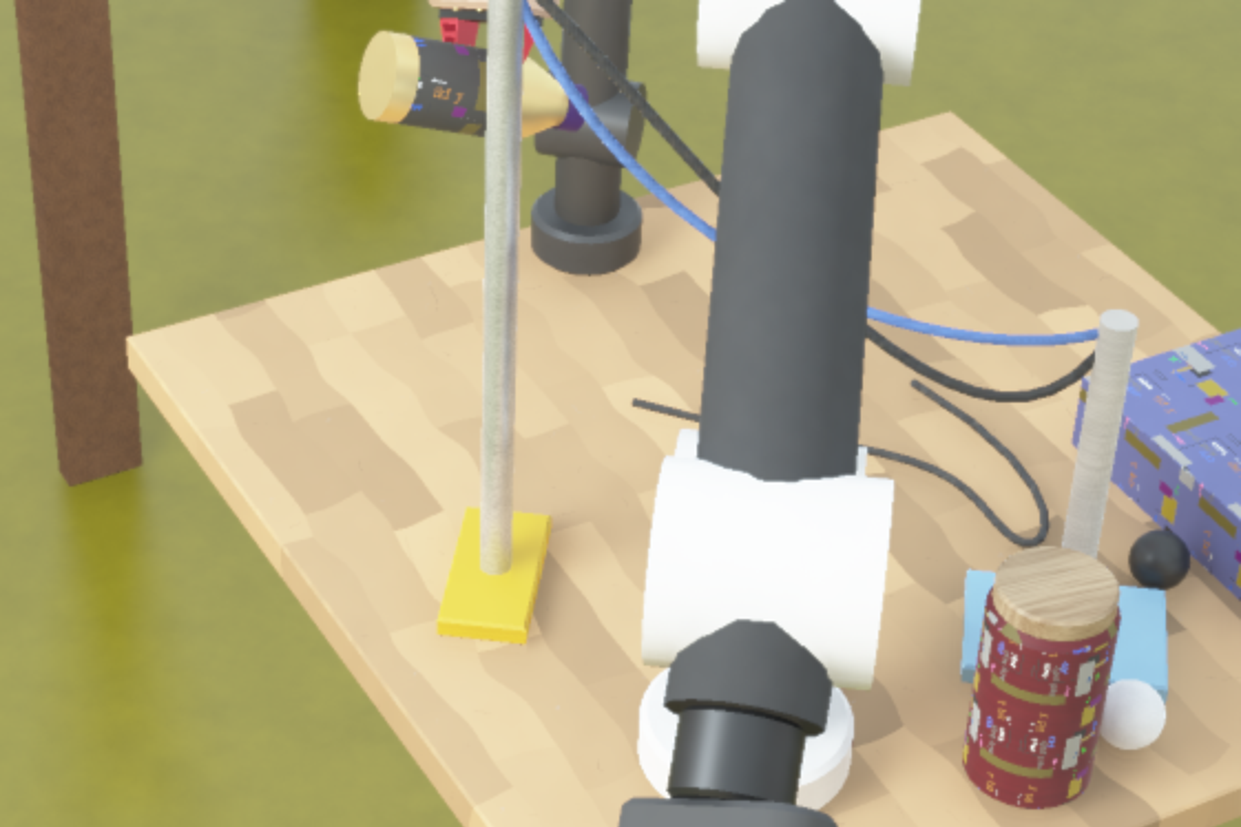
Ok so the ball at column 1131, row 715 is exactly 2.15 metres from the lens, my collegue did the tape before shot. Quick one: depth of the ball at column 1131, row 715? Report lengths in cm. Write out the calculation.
Depth ≈ 215.0 cm (as stated)
There's nothing to calculate: the depth is 215.0 cm.
